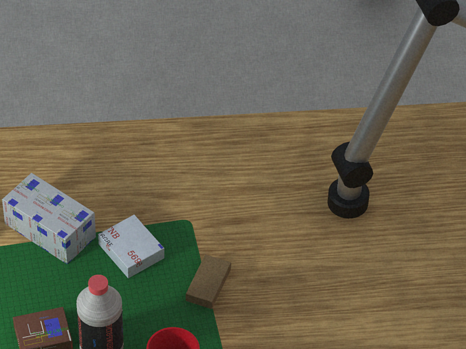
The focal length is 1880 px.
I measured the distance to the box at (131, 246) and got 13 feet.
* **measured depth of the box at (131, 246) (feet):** 13
